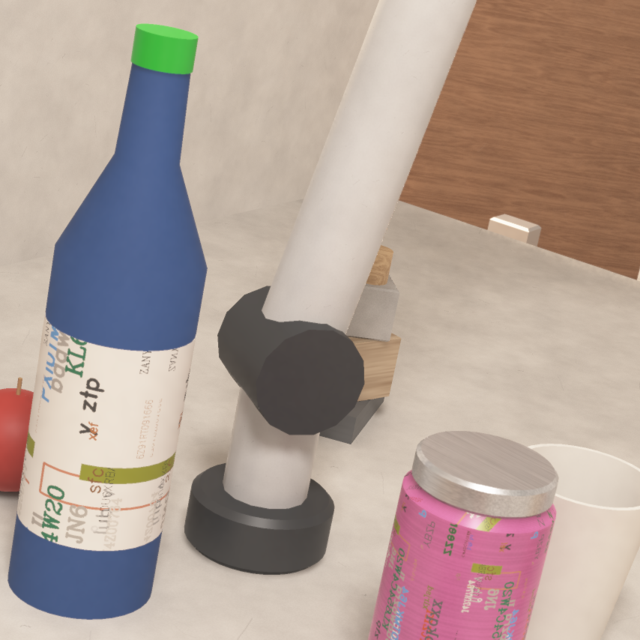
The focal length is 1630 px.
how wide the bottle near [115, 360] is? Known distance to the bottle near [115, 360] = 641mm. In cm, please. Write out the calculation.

Depth ≈ 64.1 cm (given)
Edge pixels: (45, 309), (195, 334)
Apparent size = √((195 − 45)² + (334 − 309)²) = 152 px
Actual size = depth × apparent size / focal length = 64.1 × 152 / 1630 = 6.0 cm
